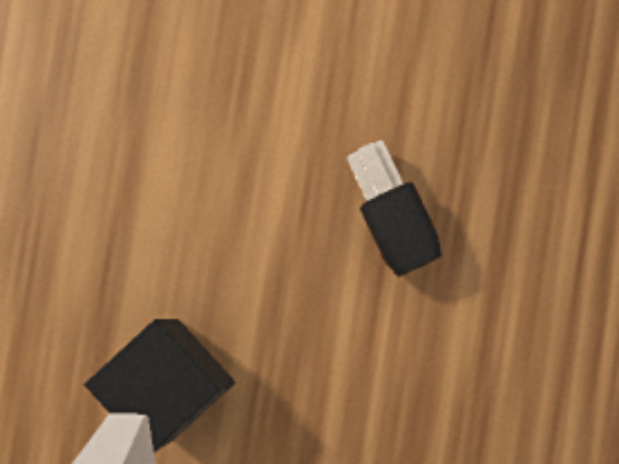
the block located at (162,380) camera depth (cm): 20.5
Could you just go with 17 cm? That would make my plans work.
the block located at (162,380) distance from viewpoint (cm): 20.5
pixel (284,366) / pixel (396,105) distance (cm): 8.8
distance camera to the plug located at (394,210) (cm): 21.8
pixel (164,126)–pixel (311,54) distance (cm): 5.1
